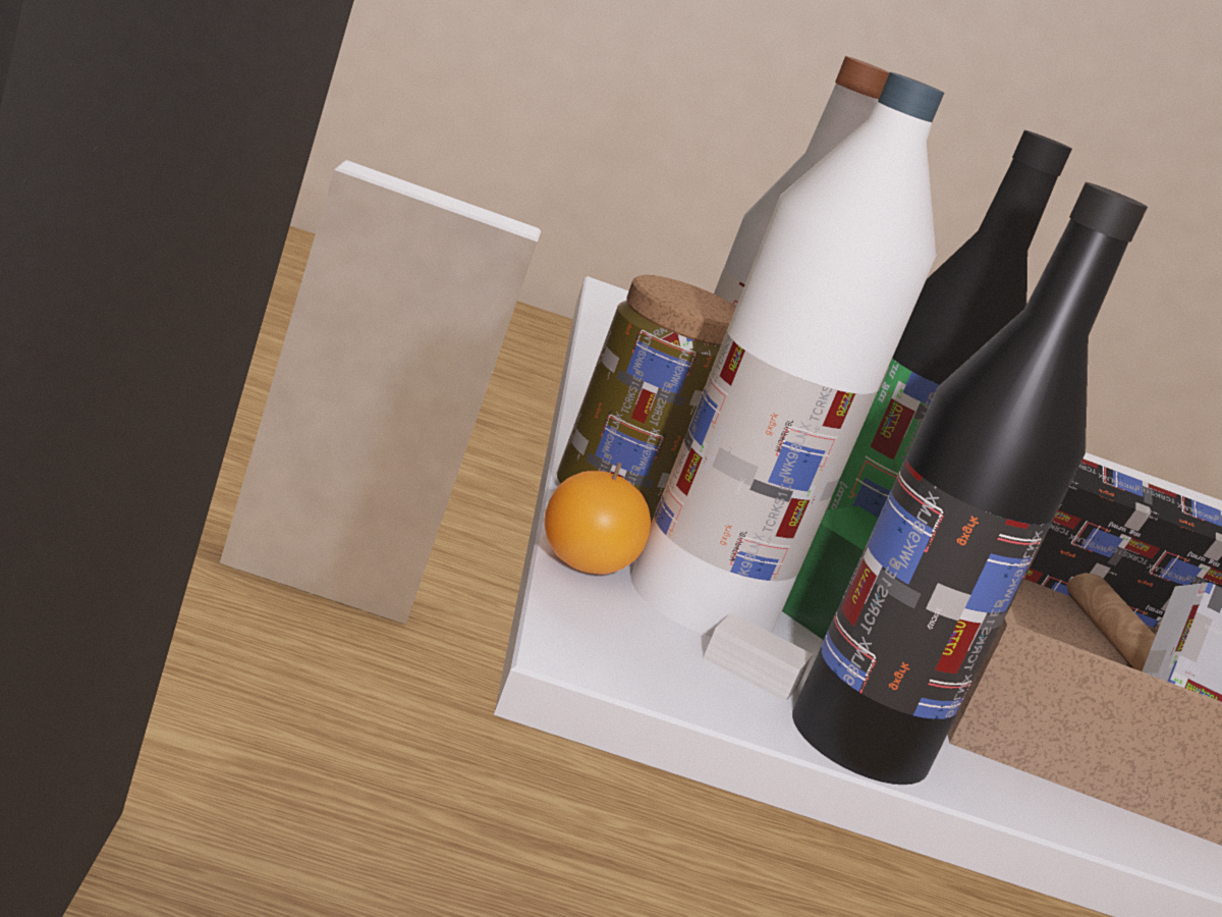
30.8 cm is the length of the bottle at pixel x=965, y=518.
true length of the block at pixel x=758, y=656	5.2 cm.
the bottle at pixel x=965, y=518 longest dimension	30.8 cm.
